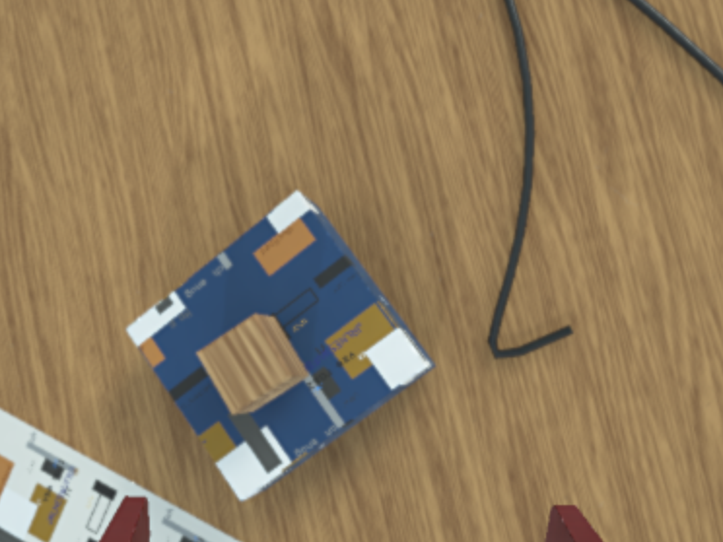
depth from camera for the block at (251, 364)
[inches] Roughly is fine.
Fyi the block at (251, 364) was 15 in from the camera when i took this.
15 in

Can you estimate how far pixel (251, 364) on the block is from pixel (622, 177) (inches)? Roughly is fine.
~8 in

